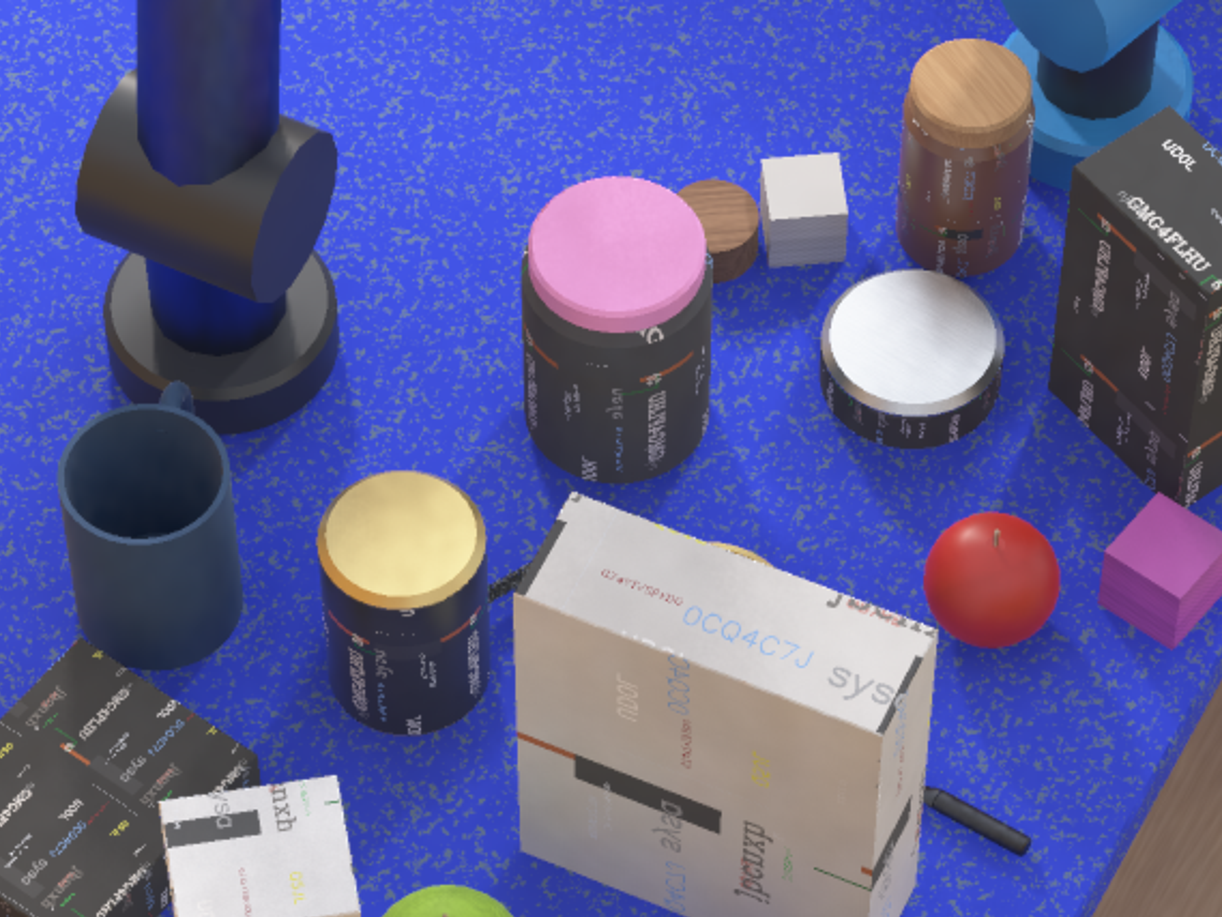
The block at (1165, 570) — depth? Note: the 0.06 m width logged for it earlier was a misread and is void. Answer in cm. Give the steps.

Real size ≈ 5.6 cm
Endpoints: (1115, 539), (1215, 602)
Size in the image = √((1215 − 1115)² + (602 − 539)²) = 118 px
Focal length ≈ 5390 px
Distance = focal length × real size / size in the image = 5390 × 5.6 / 118 = 255.8 cm
